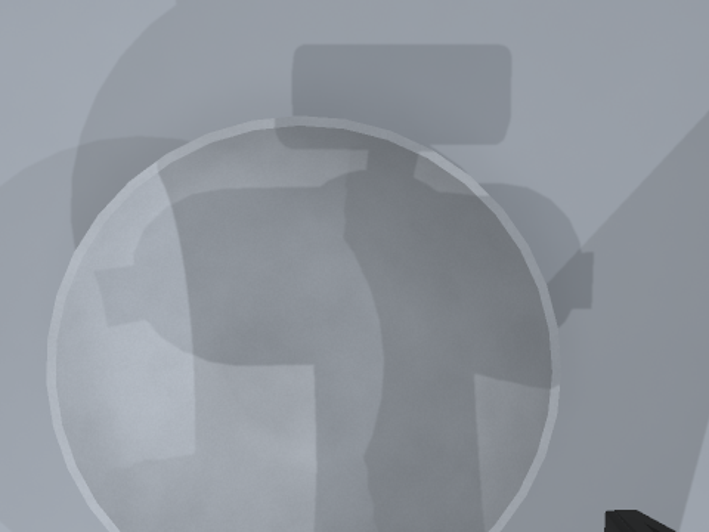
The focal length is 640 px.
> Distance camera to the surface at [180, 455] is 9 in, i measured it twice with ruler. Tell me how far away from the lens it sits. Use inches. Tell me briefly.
According to the information above, 9 in.
